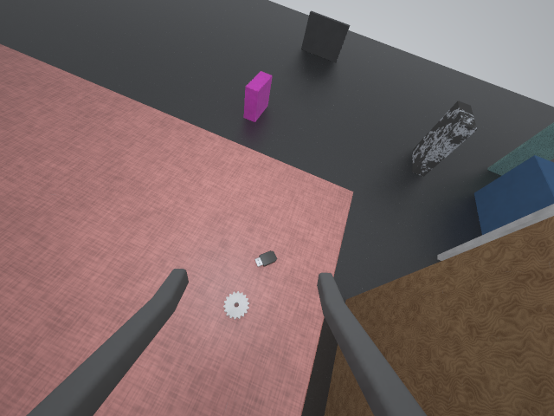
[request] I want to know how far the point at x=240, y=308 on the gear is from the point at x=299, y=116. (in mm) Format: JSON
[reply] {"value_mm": 2006}
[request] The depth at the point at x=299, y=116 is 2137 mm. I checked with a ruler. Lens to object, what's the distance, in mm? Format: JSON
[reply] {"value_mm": 2137}
